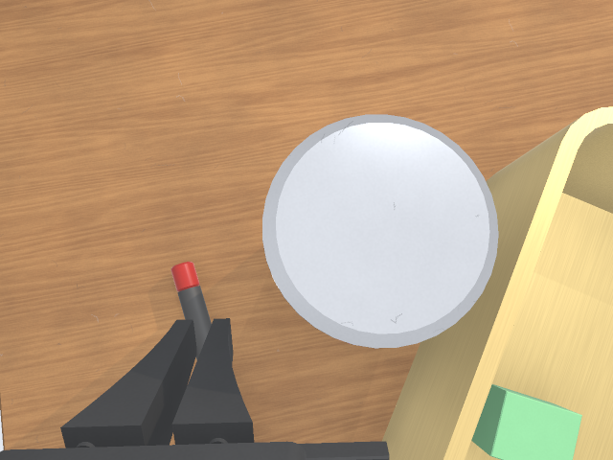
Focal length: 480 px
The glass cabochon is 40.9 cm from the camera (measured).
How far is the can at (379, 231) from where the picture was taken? The distance from the camera to the can at (379, 231) is 12.9 cm.
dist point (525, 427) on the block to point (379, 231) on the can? The distance from point (525, 427) on the block to point (379, 231) on the can is 14.2 cm.
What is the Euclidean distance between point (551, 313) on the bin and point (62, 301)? Measured in 3D, the distance from point (551, 313) on the bin to point (62, 301) is 25 cm.
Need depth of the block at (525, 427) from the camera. The depth at the block at (525, 427) is 21.1 cm.
